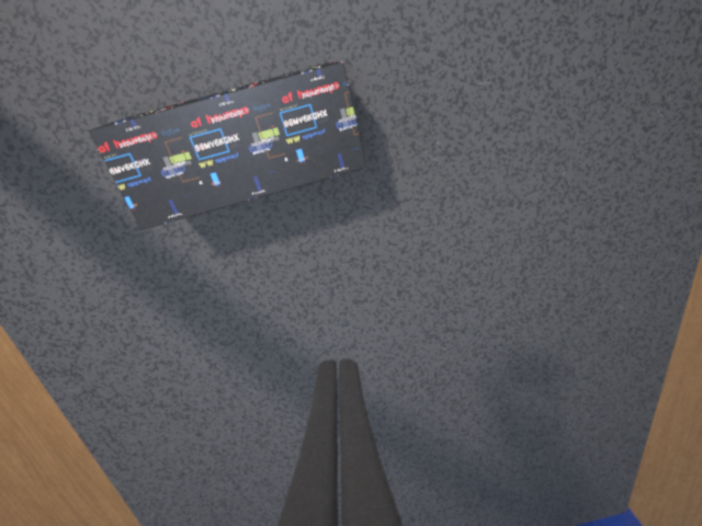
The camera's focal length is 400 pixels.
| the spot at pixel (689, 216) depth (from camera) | 531 millimetres. |
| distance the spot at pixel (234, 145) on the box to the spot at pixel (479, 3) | 274 millimetres. |
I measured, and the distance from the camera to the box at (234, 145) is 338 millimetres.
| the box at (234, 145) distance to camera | 338 millimetres. |
